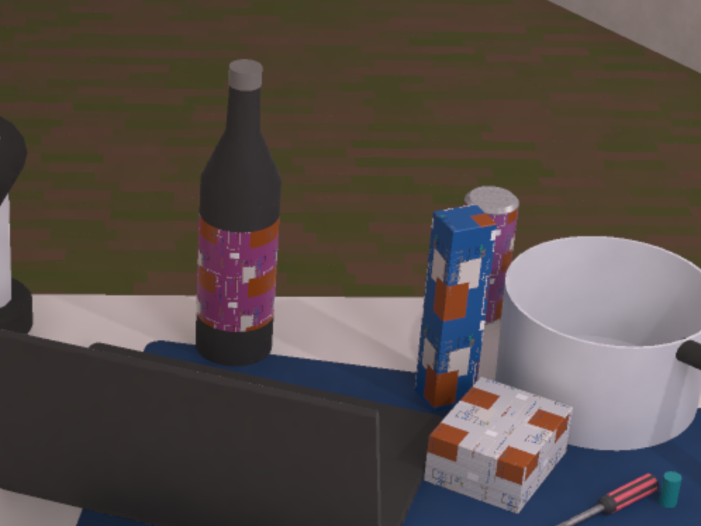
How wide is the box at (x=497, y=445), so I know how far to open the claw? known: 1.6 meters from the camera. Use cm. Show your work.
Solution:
Distance from the camera = 160.0 cm (from the question)
Edges: (437, 424), (555, 463)
Apparent span = sqrt((555 - 437)^2 + (463 - 424)^2) = 124 px
Focal length ≈ 2070 px
Real span = distance from the camera * apparent span / focal length = 160.0 * 124 / 2070 = 9.6 cm
